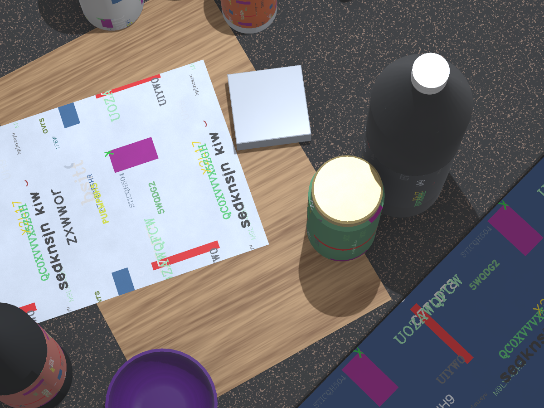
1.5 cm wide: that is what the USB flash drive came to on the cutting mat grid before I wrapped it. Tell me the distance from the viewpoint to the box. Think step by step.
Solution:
Actual span ~ 7.6 cm
Opposite edges: (232, 112), (306, 102)
Span in pixels = sqrt((306 - 232)**2 + (112 - 102)**2) = 75 px
Focal length ~ 1380 px
Depth = focal length * actual span / span in pixels = 1380 * 7.6 / 75 = 139.8 cm
